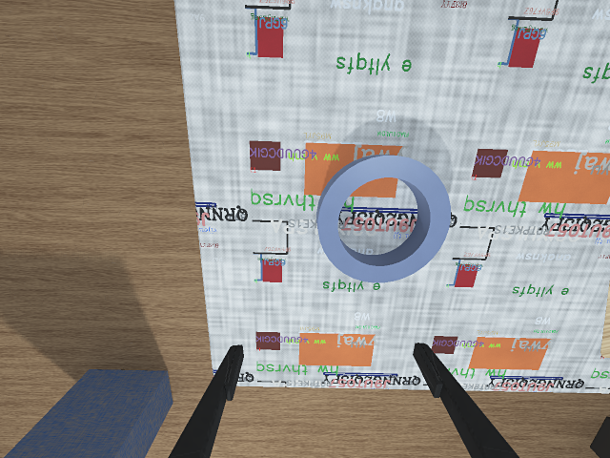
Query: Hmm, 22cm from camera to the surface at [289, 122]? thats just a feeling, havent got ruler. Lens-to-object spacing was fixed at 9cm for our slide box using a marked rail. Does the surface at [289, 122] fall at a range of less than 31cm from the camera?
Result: yes
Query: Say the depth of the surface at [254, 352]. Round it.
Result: 27cm
